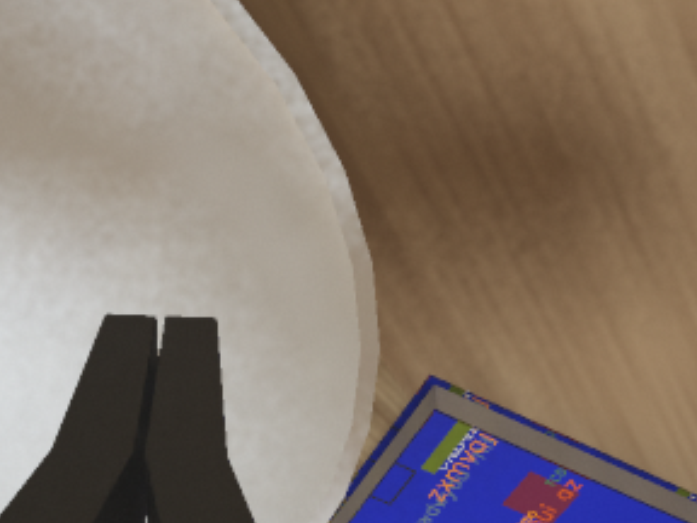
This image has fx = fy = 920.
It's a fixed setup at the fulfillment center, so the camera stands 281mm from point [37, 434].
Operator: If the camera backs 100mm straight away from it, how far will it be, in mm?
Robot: 381mm
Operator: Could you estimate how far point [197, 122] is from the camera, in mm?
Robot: 227mm
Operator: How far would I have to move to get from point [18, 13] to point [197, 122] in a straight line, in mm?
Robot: 54mm
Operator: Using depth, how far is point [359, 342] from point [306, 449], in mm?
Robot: 45mm
